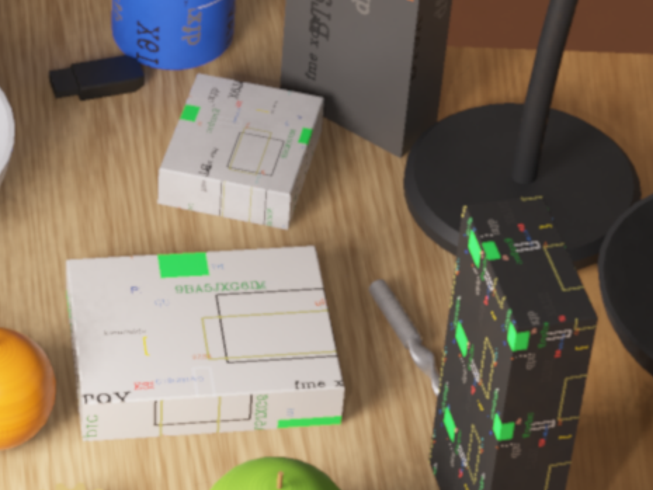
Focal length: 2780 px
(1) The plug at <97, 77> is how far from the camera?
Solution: 5.3 ft
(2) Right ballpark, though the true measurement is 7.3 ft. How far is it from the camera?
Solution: 7.3 ft
